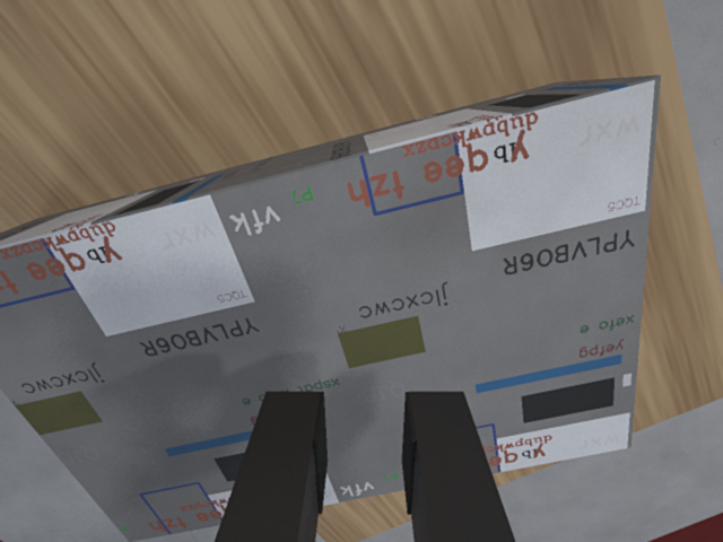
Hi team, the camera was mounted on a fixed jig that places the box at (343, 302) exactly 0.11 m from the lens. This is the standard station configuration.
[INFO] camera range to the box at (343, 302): 0.11 m.
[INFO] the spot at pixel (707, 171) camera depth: 0.149 m.
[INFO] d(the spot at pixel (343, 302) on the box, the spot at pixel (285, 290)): 0.017 m.
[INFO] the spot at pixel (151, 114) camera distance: 0.134 m.
